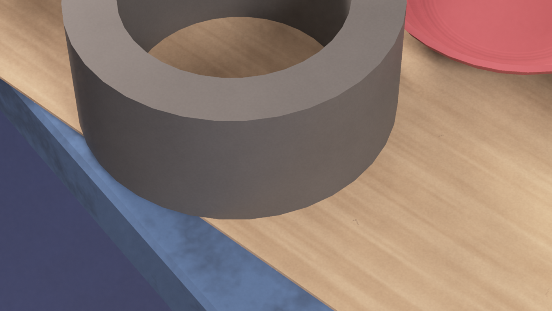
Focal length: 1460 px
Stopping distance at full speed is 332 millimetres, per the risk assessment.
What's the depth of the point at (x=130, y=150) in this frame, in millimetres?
462
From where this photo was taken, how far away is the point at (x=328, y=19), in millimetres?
510
